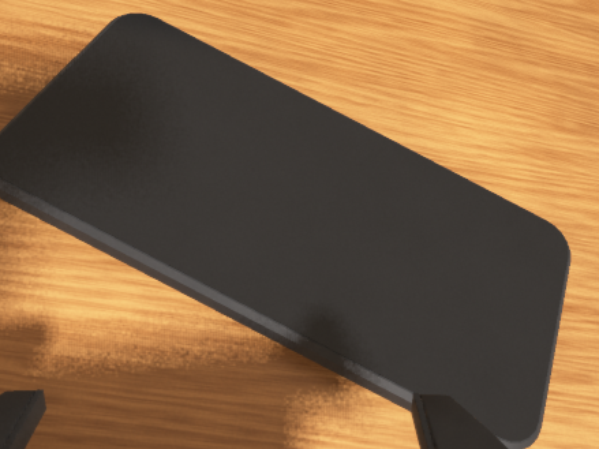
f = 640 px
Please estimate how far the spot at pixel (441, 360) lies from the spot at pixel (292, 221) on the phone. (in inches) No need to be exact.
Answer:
That's roughly 2 inches.
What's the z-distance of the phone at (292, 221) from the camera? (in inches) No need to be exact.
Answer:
About 7 inches.
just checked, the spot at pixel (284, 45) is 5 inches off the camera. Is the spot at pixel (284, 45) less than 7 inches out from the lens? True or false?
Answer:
True.
